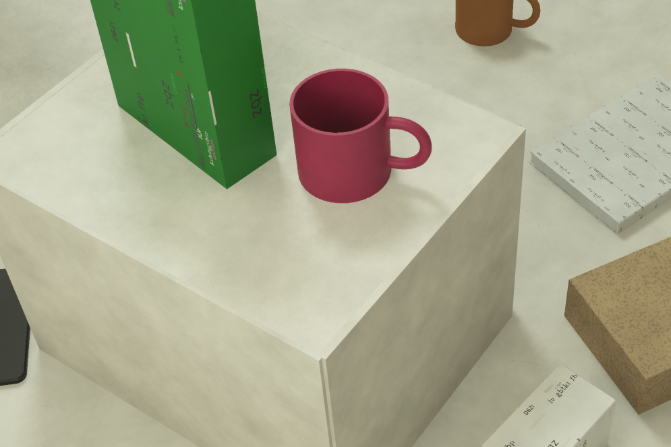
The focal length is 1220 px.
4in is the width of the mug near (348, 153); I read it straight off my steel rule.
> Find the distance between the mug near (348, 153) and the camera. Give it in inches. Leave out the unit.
42.5
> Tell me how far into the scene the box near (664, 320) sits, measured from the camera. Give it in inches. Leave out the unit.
52.2
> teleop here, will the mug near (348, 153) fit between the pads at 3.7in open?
No
